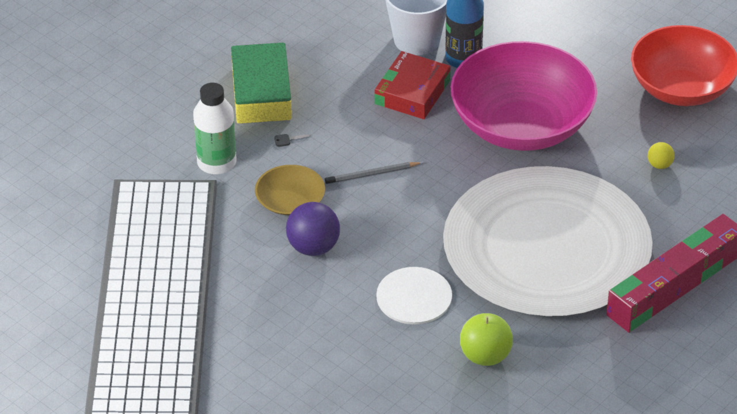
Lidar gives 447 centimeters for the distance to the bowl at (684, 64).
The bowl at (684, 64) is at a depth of 447 centimeters.
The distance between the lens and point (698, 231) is 409 centimeters.
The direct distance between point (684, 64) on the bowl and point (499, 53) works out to 35 centimeters.
